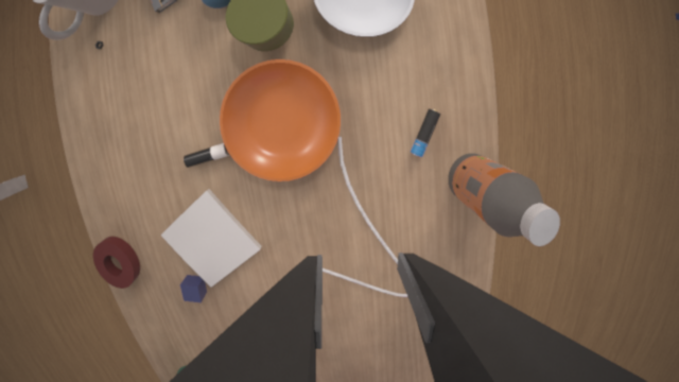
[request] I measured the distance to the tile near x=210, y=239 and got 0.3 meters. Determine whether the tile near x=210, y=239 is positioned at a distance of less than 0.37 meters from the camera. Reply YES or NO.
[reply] YES
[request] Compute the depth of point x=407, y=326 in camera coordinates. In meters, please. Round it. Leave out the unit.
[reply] 0.35
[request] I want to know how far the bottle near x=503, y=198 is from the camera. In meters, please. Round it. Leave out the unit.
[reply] 0.2
